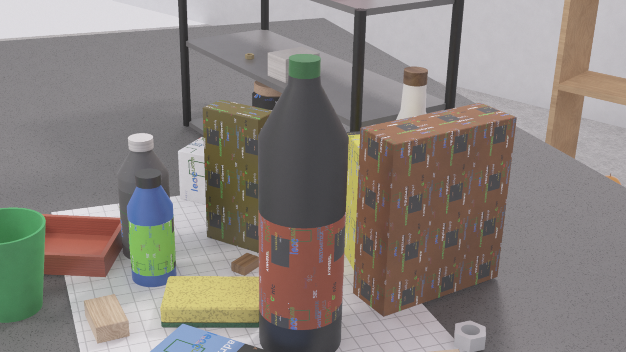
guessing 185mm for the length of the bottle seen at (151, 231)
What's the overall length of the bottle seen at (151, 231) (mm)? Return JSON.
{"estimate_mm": 141}
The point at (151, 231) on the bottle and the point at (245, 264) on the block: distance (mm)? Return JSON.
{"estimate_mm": 128}
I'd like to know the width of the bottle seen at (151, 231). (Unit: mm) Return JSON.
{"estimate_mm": 51}
